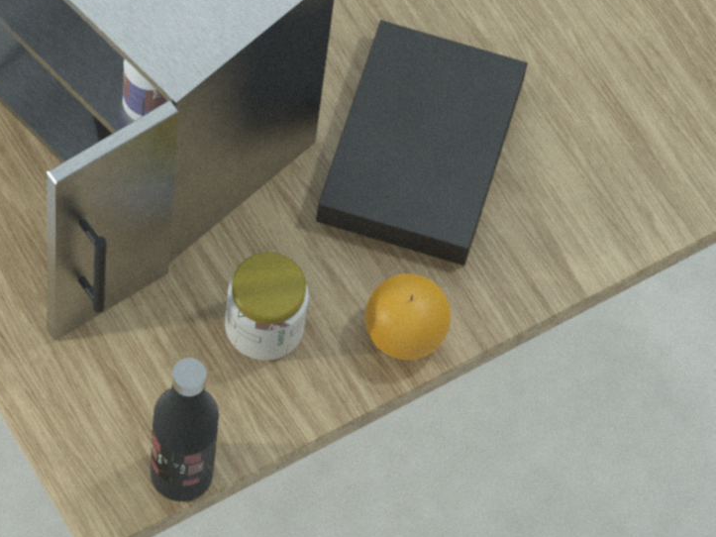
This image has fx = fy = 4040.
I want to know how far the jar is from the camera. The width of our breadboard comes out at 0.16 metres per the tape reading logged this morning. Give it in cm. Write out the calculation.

Real span: about 7.5 cm
Opposite edges: (226, 301), (306, 310)
Span in pixels = sqrt((306 - 226)^2 + (310 - 301)^2) = 81 px
Depth = focal length * real span / span in pixels = 4040 * 7.5 / 81 = 374.1 cm
